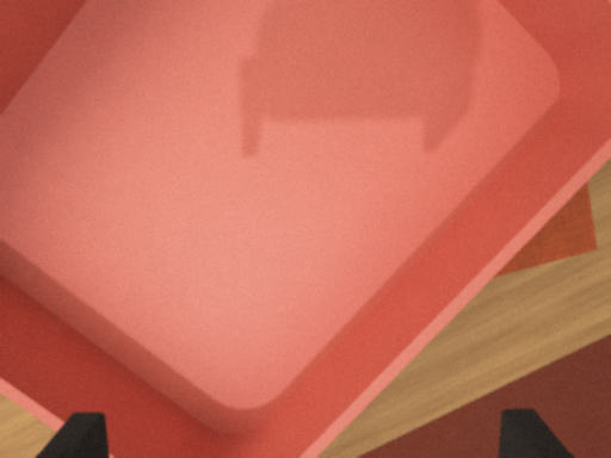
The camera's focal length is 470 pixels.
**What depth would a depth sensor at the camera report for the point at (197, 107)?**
I'd estimate 0.253 metres.

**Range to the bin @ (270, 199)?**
The depth is 0.264 metres.

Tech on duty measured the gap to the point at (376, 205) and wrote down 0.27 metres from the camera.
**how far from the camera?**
It's 0.27 metres away.

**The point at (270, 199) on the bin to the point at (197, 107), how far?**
It comes to 0.063 metres.

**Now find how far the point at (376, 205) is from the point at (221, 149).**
Straight line: 0.093 metres.

